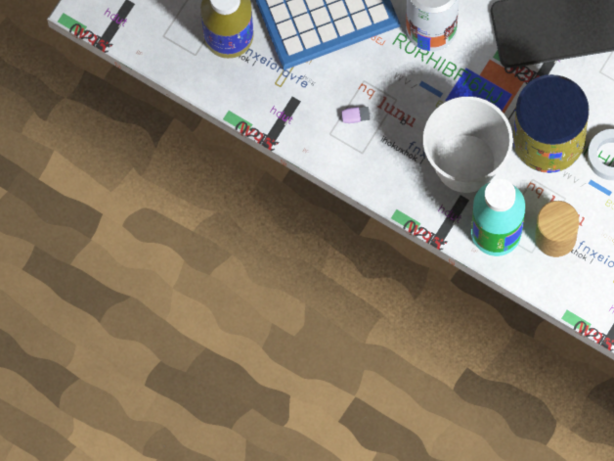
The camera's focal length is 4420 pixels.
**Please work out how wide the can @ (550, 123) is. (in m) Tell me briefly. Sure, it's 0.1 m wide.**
0.1 m

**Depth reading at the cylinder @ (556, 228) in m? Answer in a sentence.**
That's 6.14 m.

